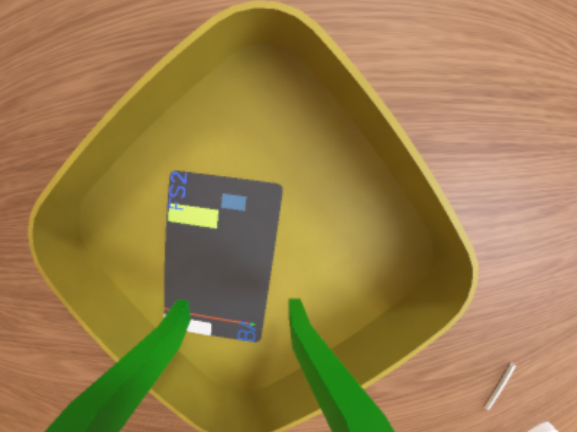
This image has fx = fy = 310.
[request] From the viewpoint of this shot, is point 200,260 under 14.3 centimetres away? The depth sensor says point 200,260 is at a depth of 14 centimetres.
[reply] yes
